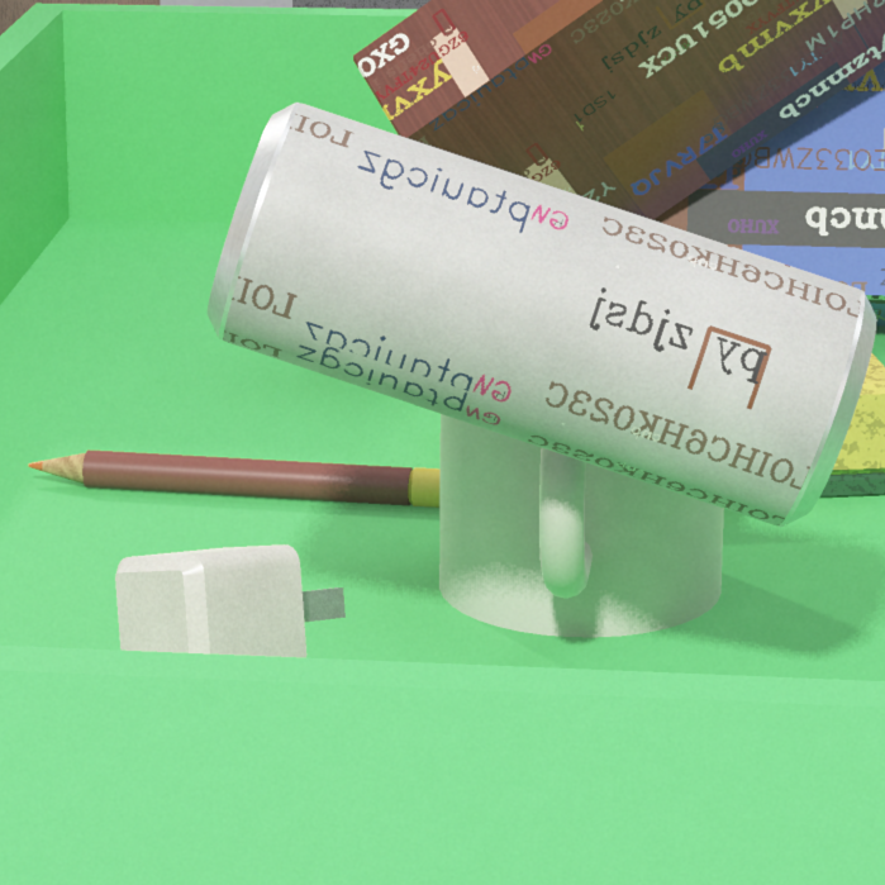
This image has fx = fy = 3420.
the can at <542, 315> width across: 5 centimeters
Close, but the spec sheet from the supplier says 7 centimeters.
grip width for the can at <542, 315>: 7 centimeters
